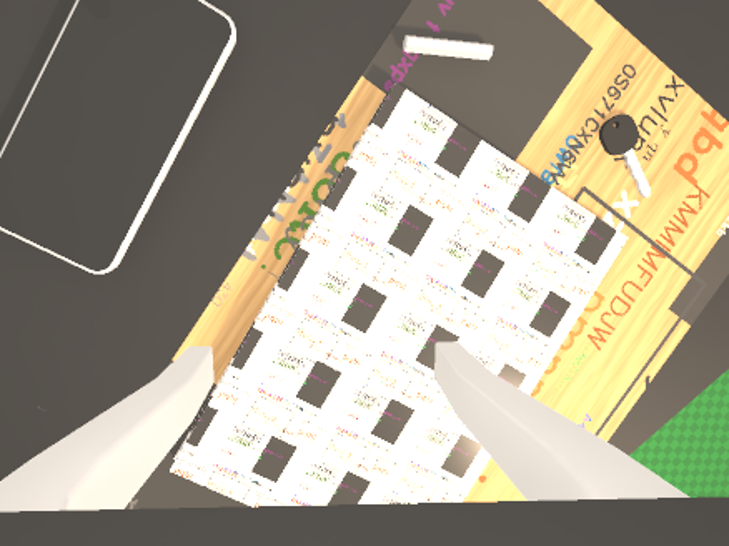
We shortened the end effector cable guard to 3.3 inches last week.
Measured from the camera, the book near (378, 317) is 9.4 inches away.
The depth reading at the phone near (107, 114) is 7.4 inches.
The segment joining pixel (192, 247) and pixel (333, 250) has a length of 3.1 inches.
